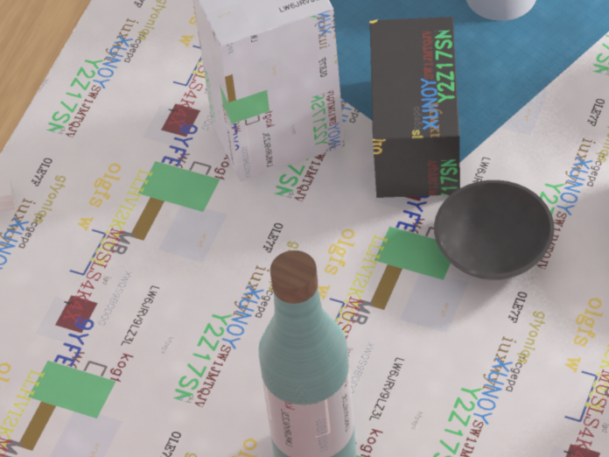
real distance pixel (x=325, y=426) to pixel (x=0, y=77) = 1.46 m.
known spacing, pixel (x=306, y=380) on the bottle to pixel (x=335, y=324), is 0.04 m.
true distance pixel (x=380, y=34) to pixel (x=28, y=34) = 1.17 m.
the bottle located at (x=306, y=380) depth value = 1.37 m.
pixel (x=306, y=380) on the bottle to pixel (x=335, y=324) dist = 0.04 m.
